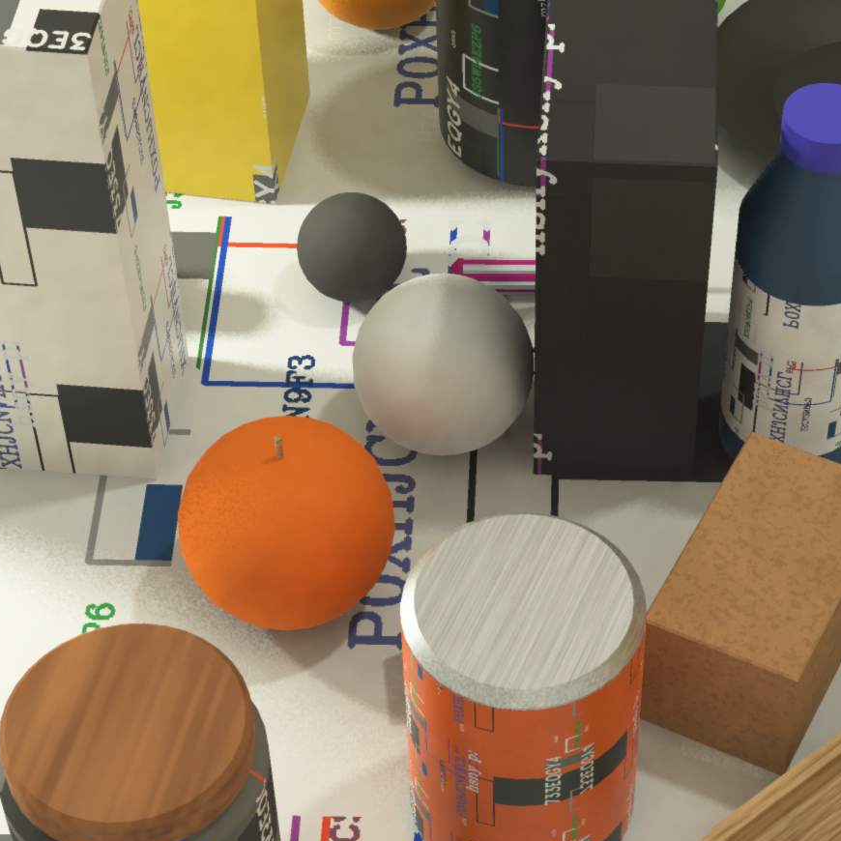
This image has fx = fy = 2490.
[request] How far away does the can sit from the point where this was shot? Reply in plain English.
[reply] Maybe 72.4 cm.
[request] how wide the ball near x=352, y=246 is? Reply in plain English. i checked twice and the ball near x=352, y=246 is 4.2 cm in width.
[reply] 4.2 cm wide.
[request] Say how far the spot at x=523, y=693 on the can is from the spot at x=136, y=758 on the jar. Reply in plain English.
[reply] 11.3 cm
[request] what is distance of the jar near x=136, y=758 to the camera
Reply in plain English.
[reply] The camera is 69.7 cm from the jar near x=136, y=758.
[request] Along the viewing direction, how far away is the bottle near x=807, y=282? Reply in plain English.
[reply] That's 84.2 cm.
